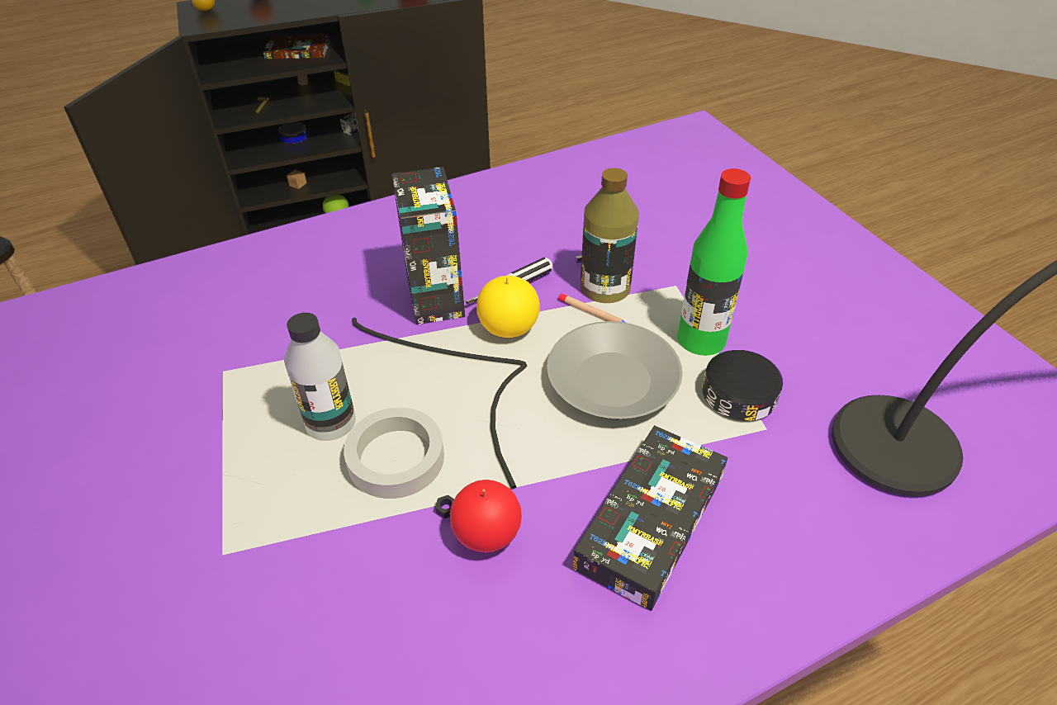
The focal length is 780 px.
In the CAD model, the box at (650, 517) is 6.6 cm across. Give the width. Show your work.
True size = 6.6 cm, as given
Answer: 6.6 cm
